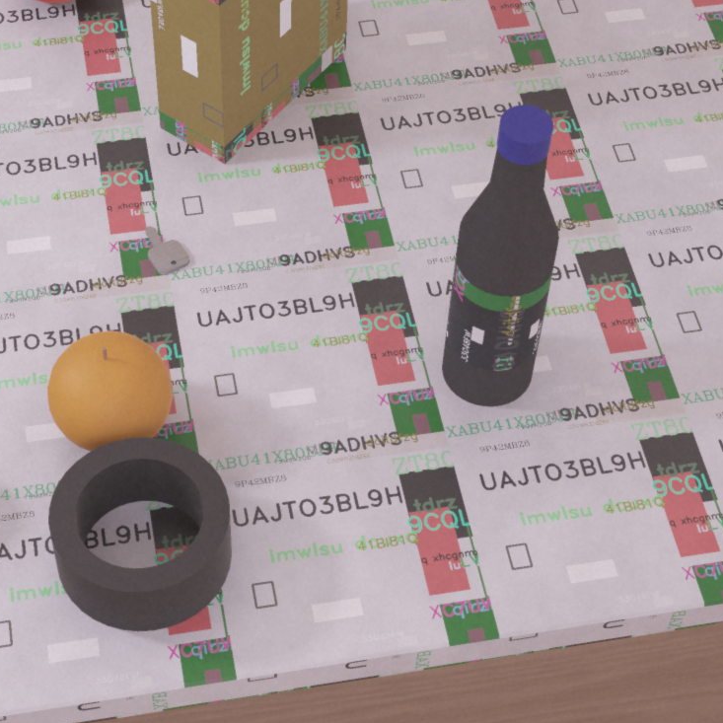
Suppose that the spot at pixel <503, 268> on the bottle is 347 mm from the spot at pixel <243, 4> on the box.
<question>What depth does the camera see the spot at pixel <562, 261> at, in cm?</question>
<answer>151.3</answer>
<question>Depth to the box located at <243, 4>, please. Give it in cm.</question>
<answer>144.8</answer>
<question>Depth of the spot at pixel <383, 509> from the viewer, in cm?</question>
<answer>135.7</answer>
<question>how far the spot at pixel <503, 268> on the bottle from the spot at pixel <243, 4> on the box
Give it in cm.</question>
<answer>34.7</answer>
